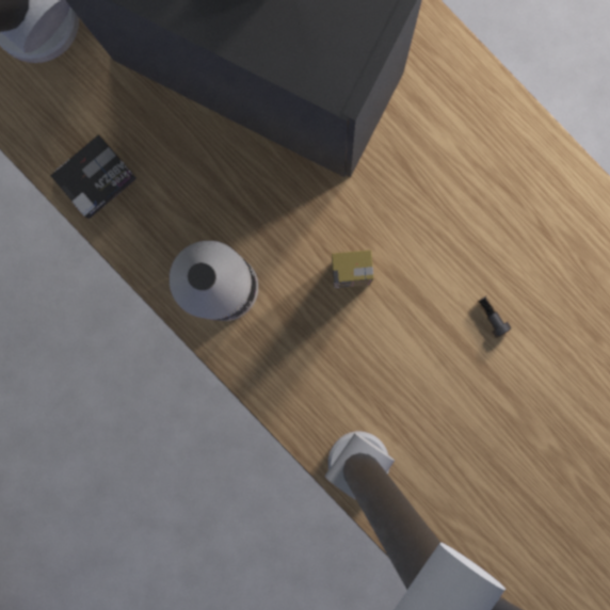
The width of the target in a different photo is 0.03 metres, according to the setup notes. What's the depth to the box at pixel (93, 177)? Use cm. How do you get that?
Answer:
Actual size ~ 8.3 cm
Edge pixels: (68, 197), (118, 155)
Size in the image = sqrt((118 - 68)**2 + (197 - 155)**2) = 65 px
Focal length ~ 1390 px
Depth = focal length * actual size / size in the image = 1390 * 8.3 / 65 = 177.5 cm
